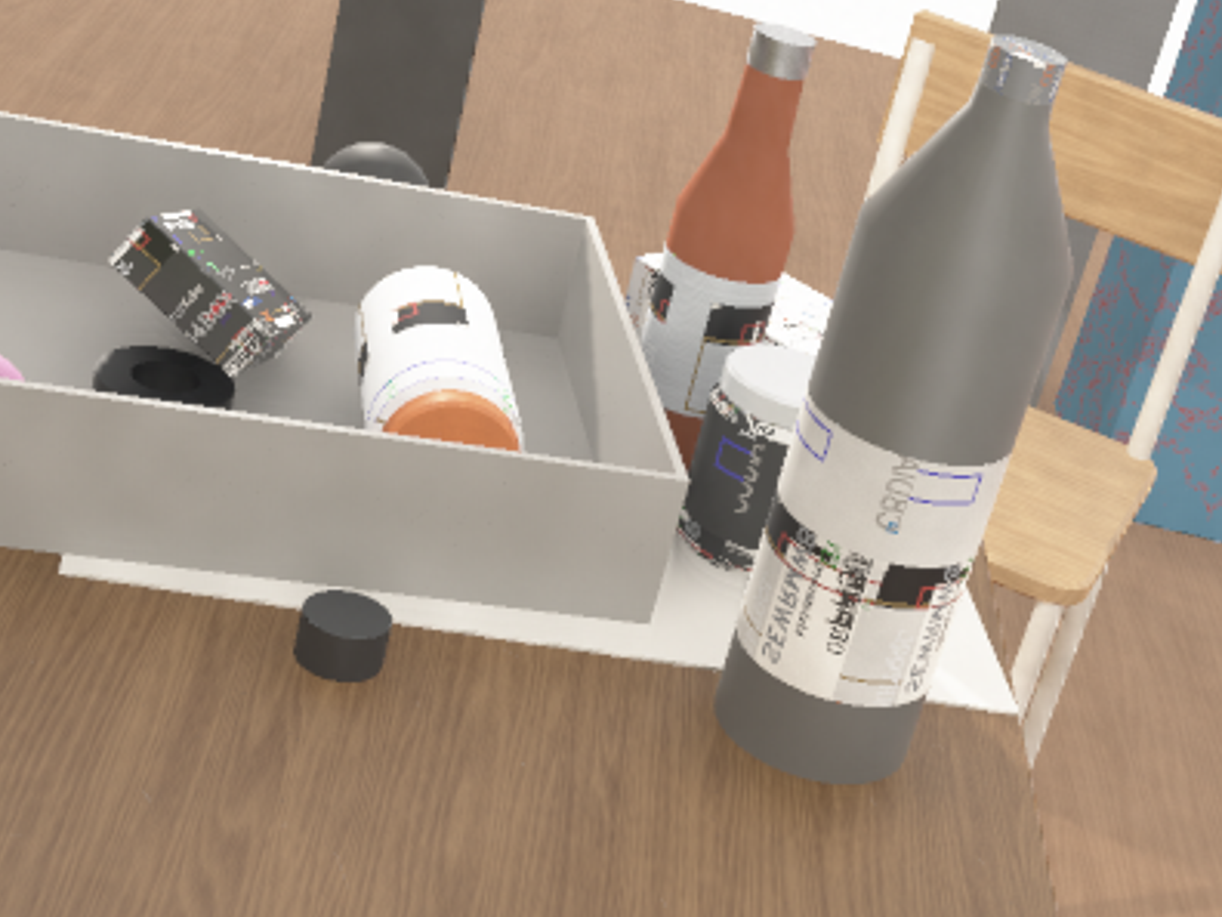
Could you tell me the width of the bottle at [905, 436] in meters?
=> 0.085
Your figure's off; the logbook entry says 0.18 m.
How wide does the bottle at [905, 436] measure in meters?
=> 0.18
